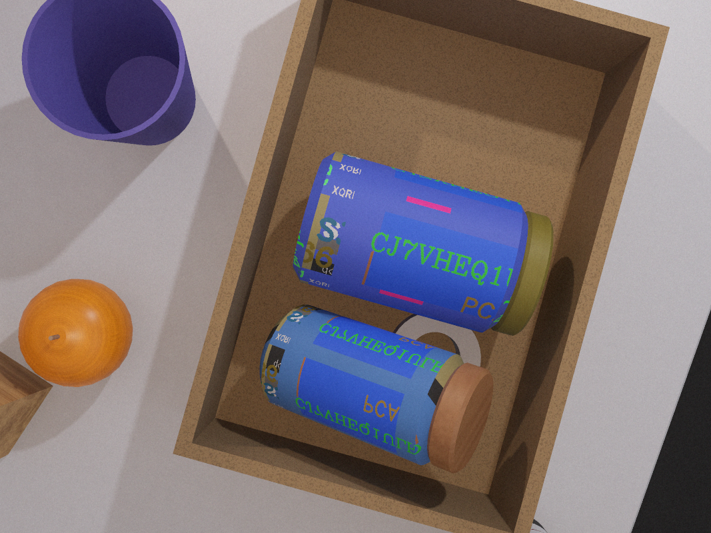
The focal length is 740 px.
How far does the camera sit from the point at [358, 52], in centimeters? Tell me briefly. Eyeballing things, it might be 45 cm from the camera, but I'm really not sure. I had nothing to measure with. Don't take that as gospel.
Roughly 48.2 centimetres.
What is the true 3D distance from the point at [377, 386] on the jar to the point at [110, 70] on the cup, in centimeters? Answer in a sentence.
It's about 26.6 centimetres.
